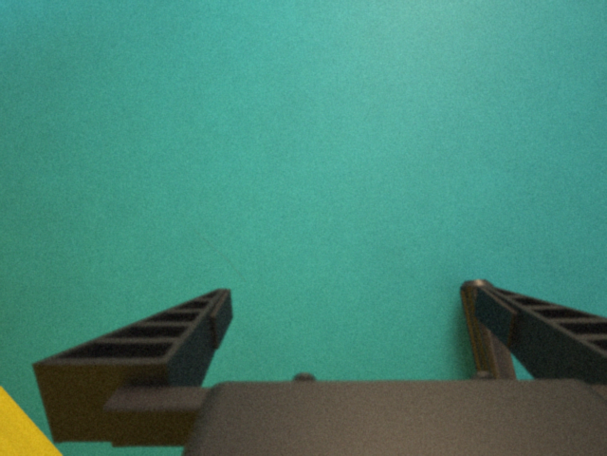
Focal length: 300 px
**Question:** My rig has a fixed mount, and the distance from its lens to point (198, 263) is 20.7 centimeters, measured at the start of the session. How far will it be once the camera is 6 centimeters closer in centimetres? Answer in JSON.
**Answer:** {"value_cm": 14.7}

